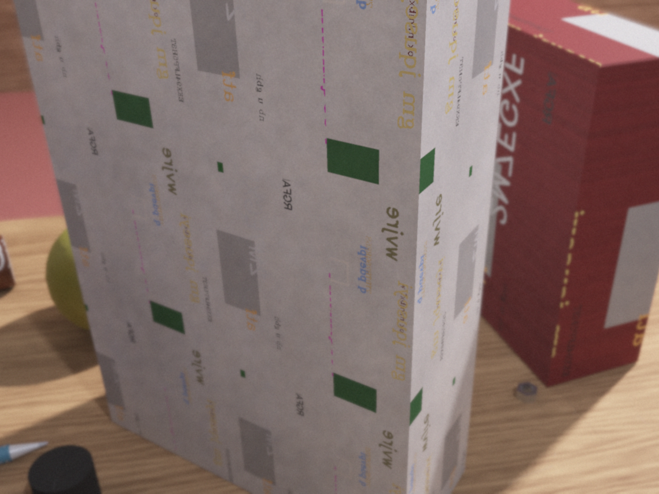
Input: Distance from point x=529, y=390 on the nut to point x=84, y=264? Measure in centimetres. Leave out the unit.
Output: 22
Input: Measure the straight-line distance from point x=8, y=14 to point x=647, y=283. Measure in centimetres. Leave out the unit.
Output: 299
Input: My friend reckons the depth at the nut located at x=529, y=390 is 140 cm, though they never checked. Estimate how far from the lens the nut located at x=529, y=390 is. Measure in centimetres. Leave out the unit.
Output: 37
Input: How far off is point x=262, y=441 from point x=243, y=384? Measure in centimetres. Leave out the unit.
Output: 3
